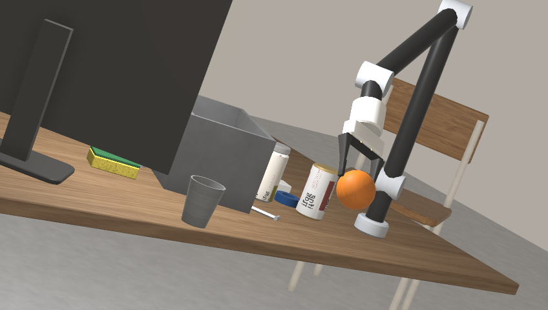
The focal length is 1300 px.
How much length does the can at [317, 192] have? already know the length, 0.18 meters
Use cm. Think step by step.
Real size = 18.0 cm (as stated)
So the length is 18.0 cm.
